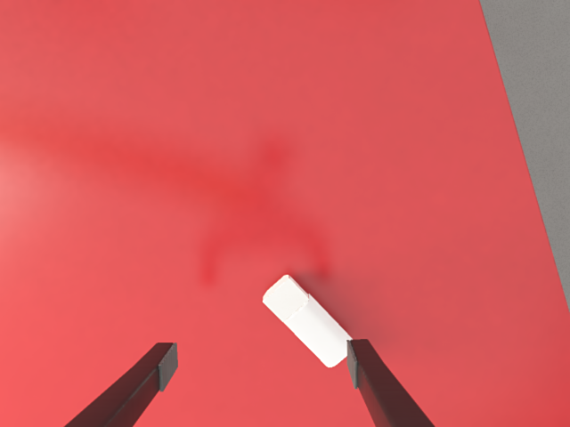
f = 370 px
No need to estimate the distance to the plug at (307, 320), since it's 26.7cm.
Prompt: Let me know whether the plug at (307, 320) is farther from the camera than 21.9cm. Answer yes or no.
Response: yes

